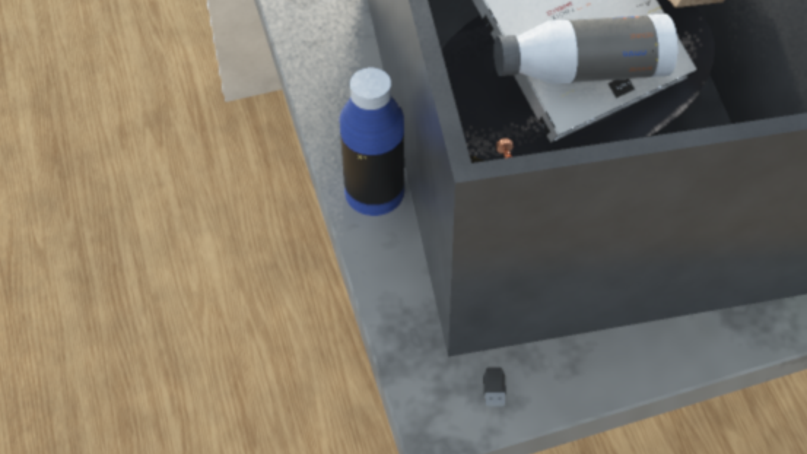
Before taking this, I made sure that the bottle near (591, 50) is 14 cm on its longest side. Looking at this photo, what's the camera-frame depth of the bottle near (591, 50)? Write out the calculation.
Physical size = 14.0 cm (given)
Edge pixels: (495, 56), (676, 44)
Size in the image = √((676 - 495)² + (56 - 44)²) = 181 px
Focal length ≈ 1280 px
Distance = focal length · physical size / size in the image = 1280 · 14.0 / 181 = 99.0 cm
